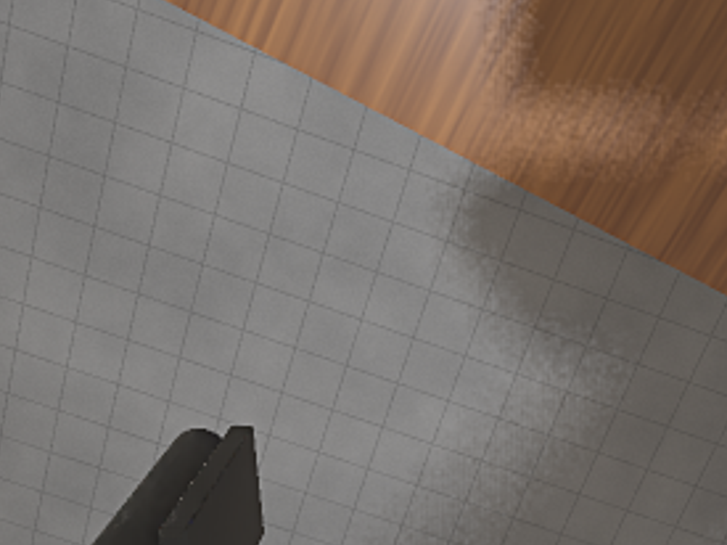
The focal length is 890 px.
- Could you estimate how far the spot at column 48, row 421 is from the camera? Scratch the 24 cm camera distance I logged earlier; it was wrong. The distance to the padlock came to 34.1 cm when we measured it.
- The camera sees the spot at column 48, row 421 at a depth of 36.7 cm.
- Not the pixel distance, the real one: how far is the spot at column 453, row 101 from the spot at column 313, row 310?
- Going straight from the spot at column 453, row 101 to the spot at column 313, row 310 covers 9.2 cm.
